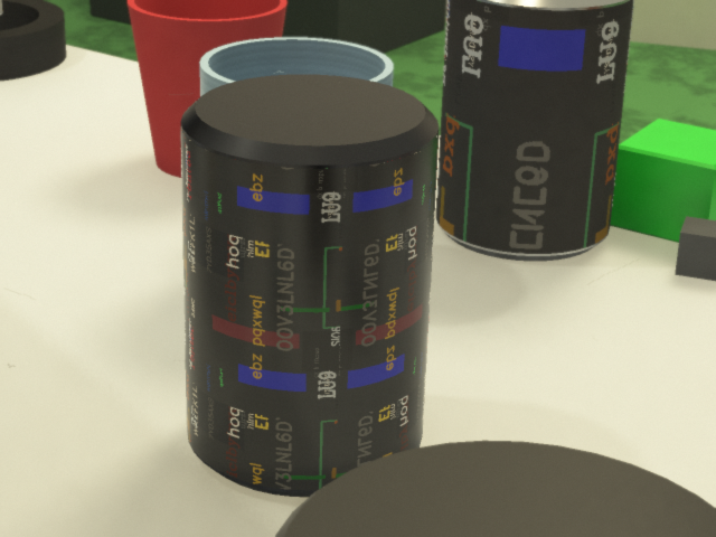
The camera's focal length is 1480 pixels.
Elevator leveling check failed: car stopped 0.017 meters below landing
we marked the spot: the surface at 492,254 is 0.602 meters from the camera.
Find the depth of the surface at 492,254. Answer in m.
0.602 meters
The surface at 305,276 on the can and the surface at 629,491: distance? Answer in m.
about 0.178 meters
